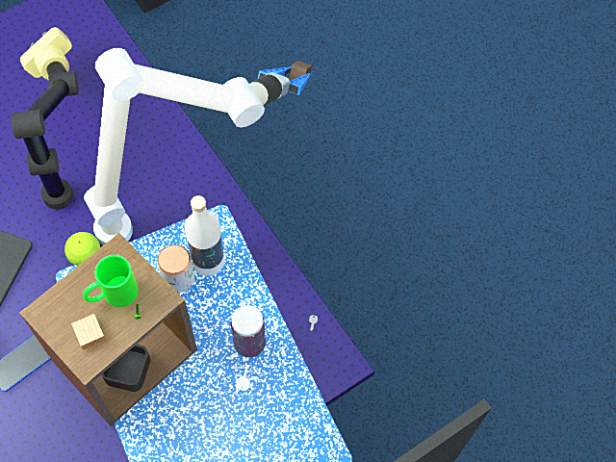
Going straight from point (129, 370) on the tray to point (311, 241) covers 1.3 m.
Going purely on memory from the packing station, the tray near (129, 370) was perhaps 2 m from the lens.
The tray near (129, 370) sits 2.2 m from the camera.
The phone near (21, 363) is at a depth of 2.2 m.
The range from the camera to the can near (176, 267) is 2.2 m.
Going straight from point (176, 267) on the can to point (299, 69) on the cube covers 0.5 m.
